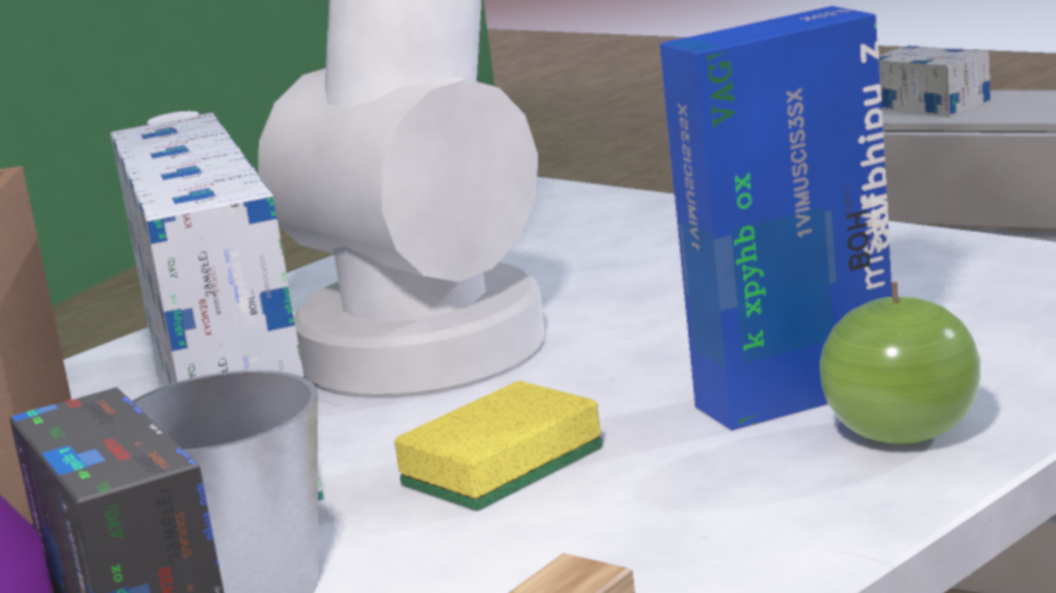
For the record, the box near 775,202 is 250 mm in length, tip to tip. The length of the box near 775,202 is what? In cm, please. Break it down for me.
Real span ≈ 25.0 cm (your figure)
No estimate is needed, so the answer is 25.0 cm.
